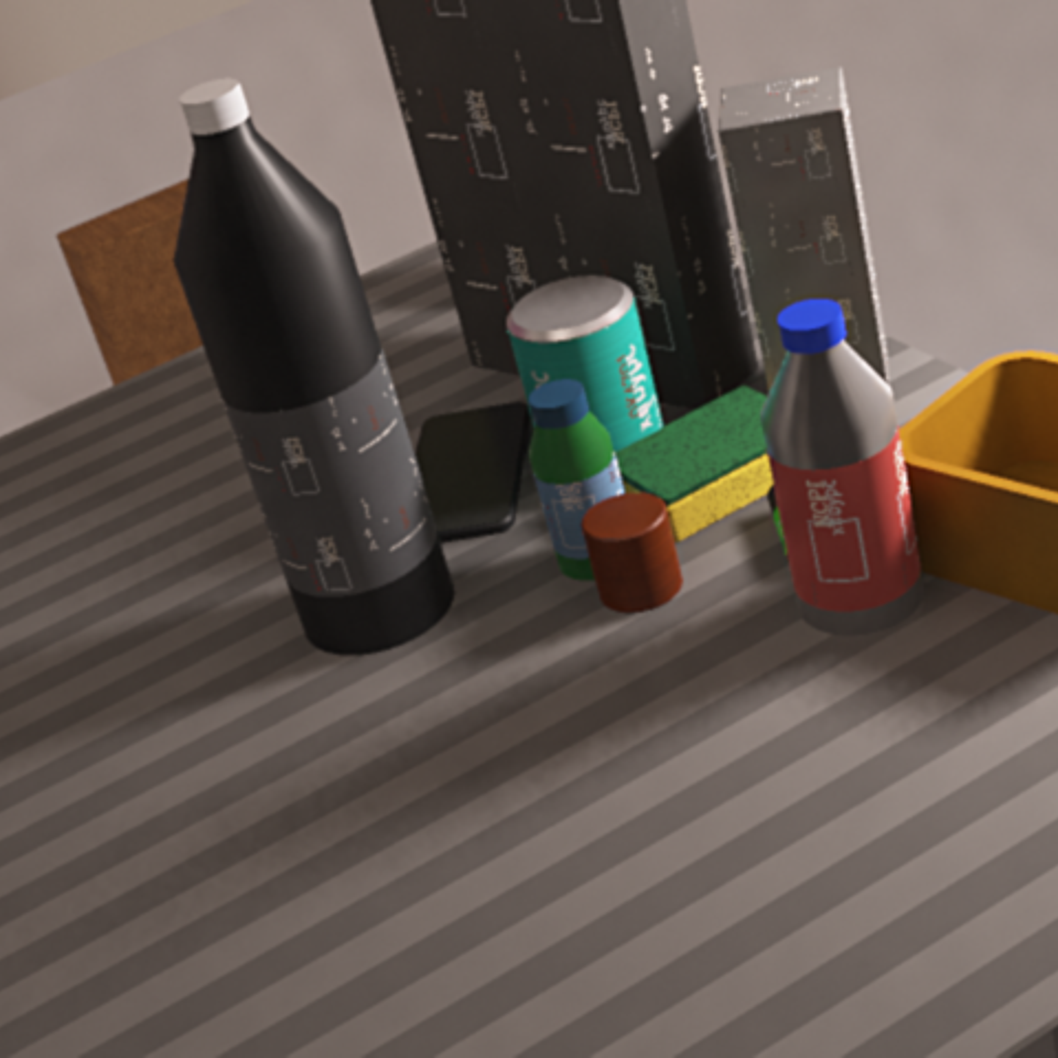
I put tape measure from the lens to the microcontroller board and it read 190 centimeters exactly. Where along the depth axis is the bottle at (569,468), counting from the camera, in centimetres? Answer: 109.7 centimeters
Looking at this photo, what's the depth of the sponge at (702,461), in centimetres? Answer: 115.4 centimeters
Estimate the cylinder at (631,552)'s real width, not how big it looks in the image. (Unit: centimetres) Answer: 4.4 centimeters
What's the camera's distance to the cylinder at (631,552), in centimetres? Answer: 107.6 centimeters
